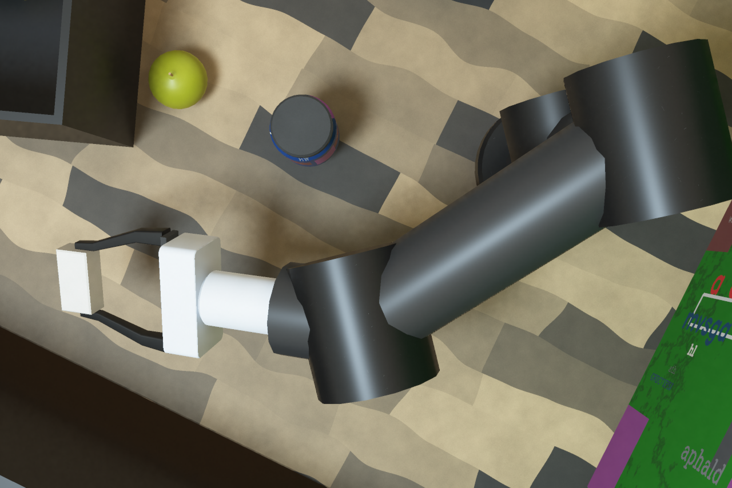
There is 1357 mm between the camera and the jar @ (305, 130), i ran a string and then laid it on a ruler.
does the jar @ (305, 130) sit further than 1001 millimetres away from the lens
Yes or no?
Yes.
